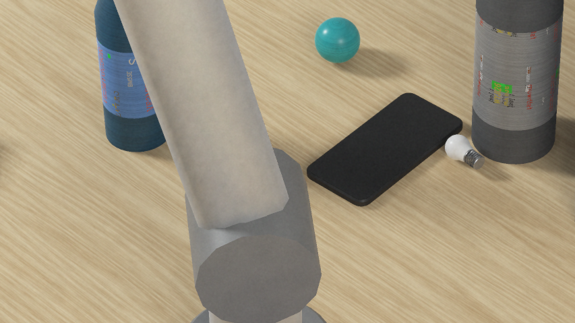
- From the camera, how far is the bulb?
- Depth: 2.26 m.
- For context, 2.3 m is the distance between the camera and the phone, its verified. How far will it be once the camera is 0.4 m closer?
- It works out to 1.9 m.
